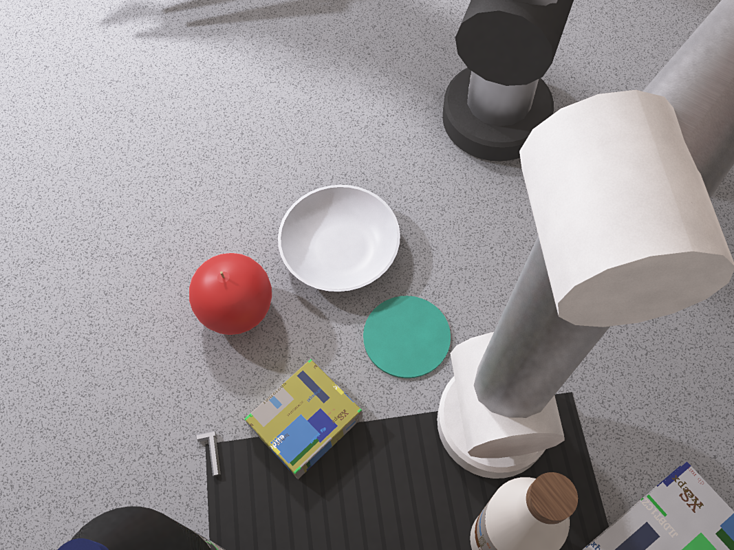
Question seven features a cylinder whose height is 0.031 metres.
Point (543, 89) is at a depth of 0.869 metres.
